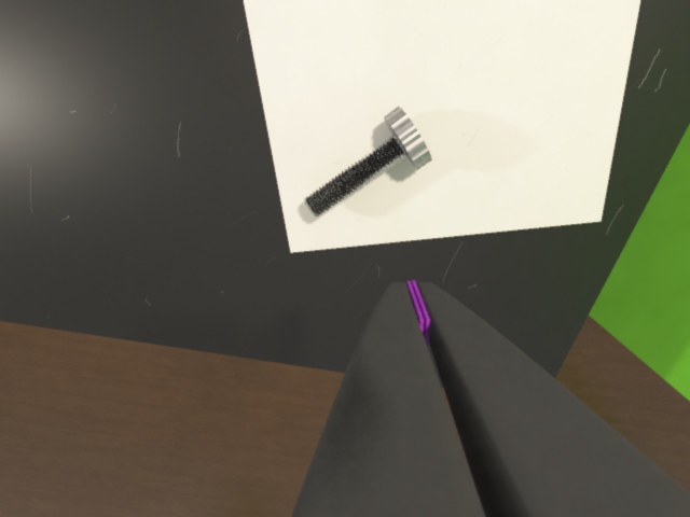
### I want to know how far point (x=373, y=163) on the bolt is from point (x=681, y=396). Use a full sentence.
Going straight from point (x=373, y=163) on the bolt to point (x=681, y=396) covers 1831 mm.

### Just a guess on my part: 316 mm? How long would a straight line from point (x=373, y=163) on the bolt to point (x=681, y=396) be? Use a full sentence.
The 3D distance between point (x=373, y=163) on the bolt and point (x=681, y=396) comes to 1831 mm.

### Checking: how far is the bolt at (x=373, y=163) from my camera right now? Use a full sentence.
The bolt at (x=373, y=163) has a depth from the camera of 269 mm.

